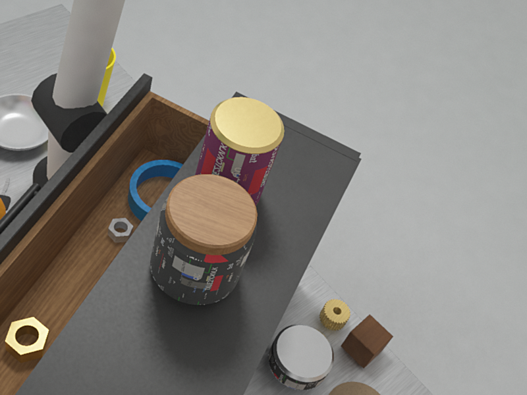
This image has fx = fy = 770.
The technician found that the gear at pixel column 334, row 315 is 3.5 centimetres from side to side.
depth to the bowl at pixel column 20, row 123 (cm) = 110.8
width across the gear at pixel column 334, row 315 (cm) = 3.5
